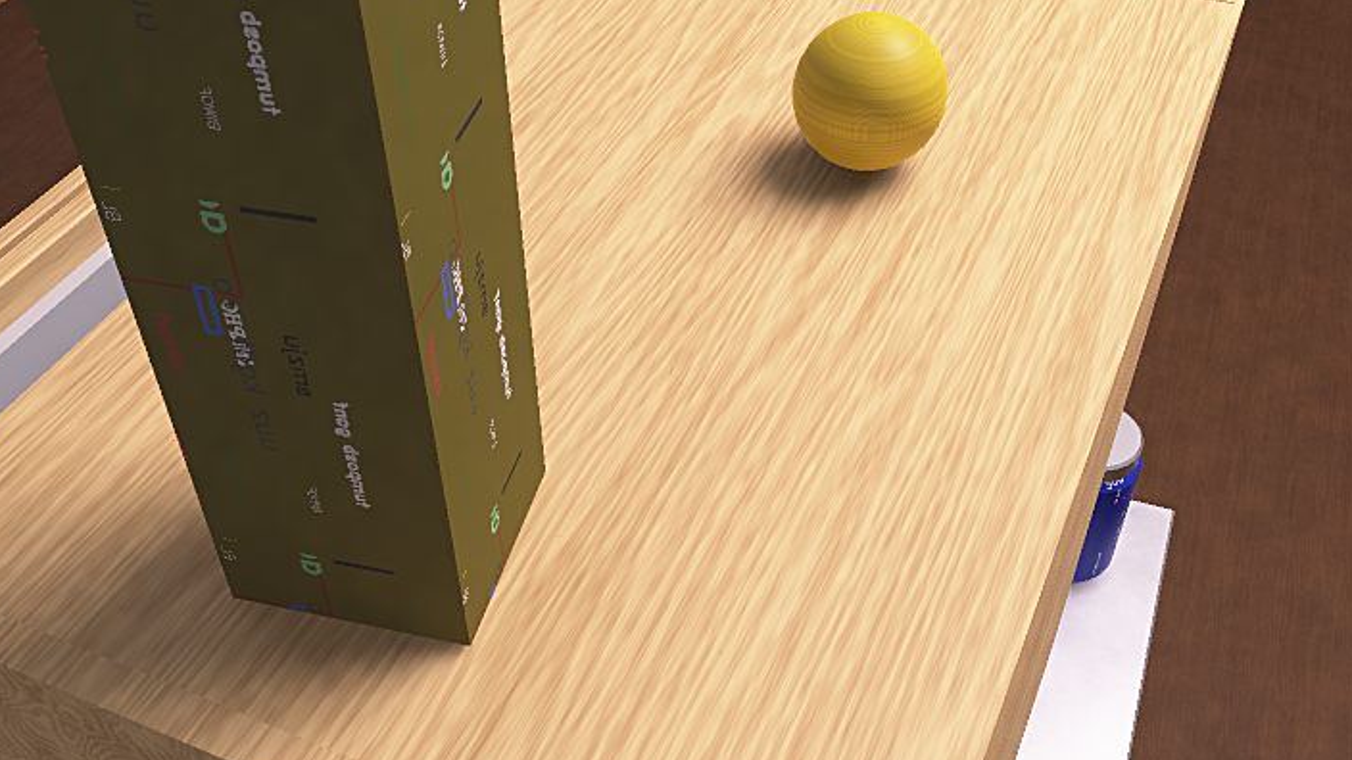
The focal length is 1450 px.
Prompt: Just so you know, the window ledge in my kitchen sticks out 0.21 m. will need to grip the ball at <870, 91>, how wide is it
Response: Around 0.055 m, I'd say.

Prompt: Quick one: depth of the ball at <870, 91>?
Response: Close to 0.507 m.

